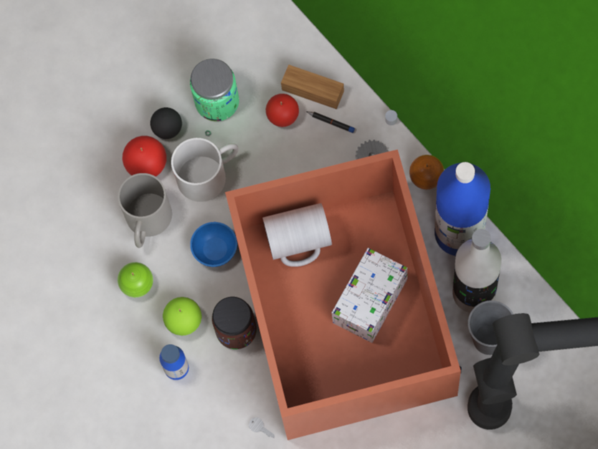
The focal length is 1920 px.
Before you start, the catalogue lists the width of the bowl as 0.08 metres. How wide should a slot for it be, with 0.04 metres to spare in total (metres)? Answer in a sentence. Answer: That would be 0.12 metres.
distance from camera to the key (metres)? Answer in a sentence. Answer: Relative to the camera, the key sits at a depth of 3.2 metres.
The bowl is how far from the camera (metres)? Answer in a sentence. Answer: The camera is separated from the bowl by 3.31 metres.
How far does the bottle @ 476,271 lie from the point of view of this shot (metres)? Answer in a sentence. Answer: The distance from the camera to the bottle @ 476,271 is 3.08 metres.
